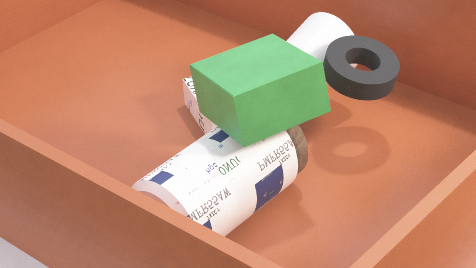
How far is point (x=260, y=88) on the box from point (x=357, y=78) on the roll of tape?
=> 12.6 centimetres.
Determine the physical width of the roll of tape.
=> 6.5 centimetres.
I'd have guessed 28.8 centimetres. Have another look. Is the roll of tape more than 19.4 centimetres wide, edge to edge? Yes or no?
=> No.
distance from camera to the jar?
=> 81.9 centimetres.
